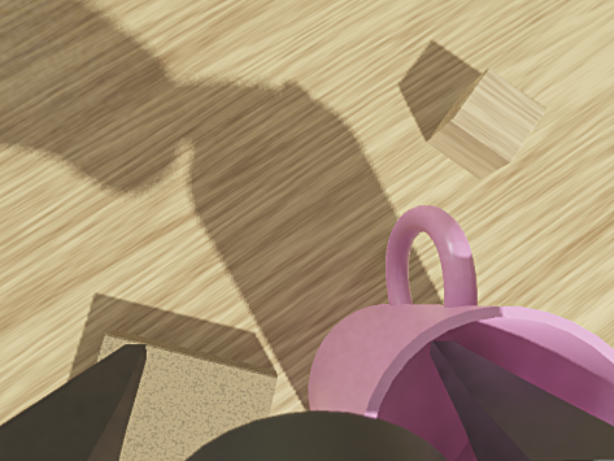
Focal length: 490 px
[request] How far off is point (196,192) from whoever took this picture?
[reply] 24.6 cm
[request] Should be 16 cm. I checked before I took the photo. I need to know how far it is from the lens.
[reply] 16 cm
